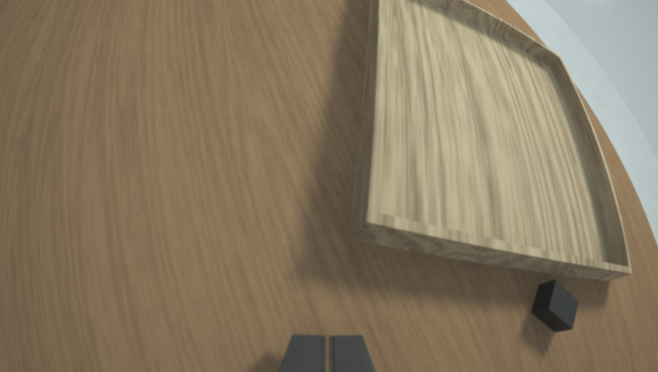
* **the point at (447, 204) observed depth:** 13.3 cm
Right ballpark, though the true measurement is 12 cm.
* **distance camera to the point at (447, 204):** 12 cm
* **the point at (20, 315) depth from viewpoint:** 6.2 cm
